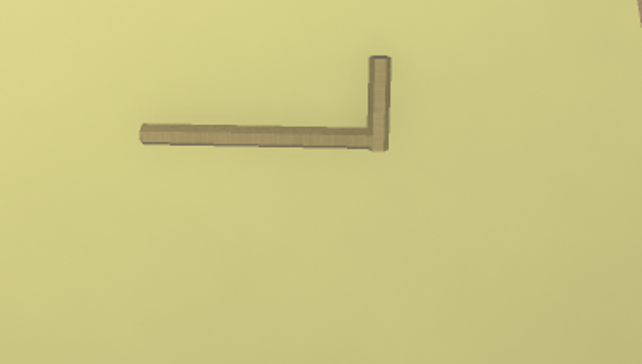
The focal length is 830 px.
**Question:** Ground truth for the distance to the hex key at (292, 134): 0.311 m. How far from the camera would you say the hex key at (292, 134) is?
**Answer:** 0.311 m

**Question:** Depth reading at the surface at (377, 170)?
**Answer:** about 0.323 m

